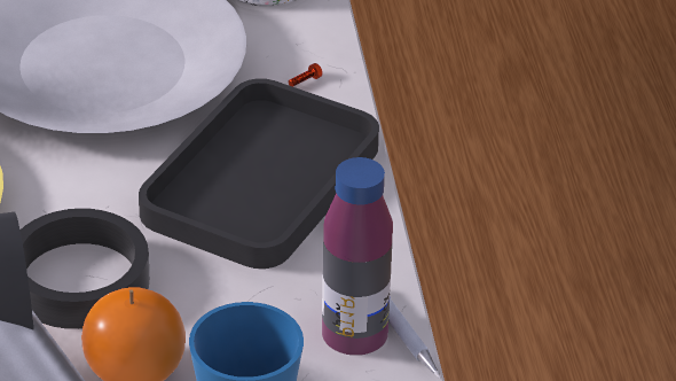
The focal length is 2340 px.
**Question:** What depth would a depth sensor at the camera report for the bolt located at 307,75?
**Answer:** 1.72 m

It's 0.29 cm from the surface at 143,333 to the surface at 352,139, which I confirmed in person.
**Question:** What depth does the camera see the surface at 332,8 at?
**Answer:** 1.8 m

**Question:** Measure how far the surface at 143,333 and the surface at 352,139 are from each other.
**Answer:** I think there's been a mix-up: it looks like 0.29 m, not 0.29 cm.

